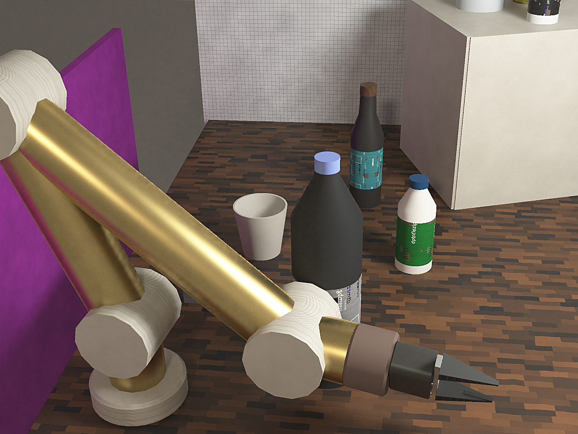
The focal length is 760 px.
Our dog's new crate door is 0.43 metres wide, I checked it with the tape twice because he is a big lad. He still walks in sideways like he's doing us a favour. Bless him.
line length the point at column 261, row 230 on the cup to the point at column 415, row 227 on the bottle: 0.25 metres
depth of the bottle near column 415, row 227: 1.19 metres
